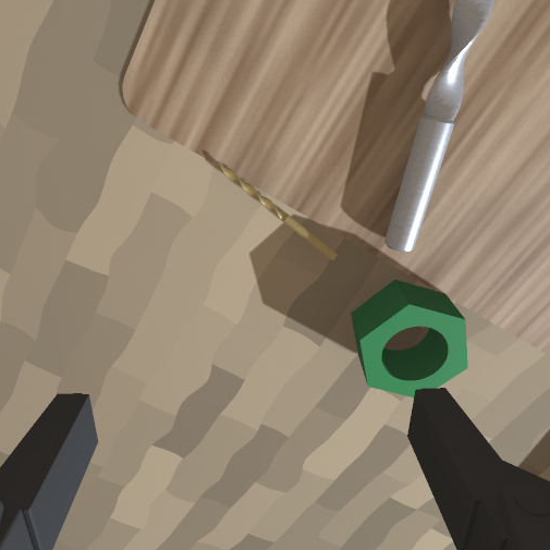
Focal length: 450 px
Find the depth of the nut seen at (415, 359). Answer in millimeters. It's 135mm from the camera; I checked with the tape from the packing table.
135

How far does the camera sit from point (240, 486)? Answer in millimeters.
167

